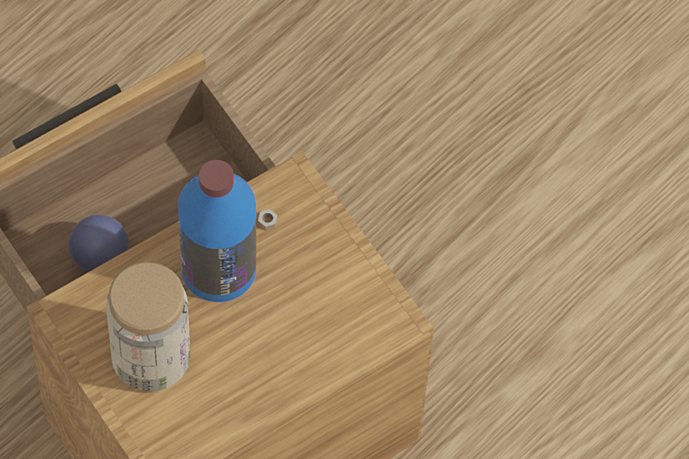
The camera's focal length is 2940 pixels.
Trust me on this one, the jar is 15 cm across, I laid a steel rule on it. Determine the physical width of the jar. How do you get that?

True span = 15.0 cm, as given
There's nothing to calculate: the width is 15.0 cm.
